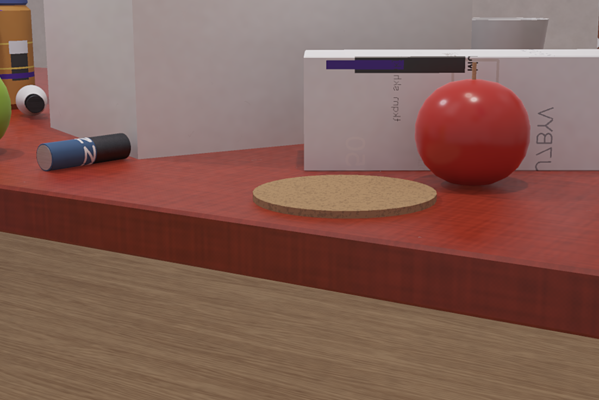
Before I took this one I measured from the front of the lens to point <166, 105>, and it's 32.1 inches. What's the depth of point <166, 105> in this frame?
32.1 inches
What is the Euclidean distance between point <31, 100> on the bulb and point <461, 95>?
22 inches
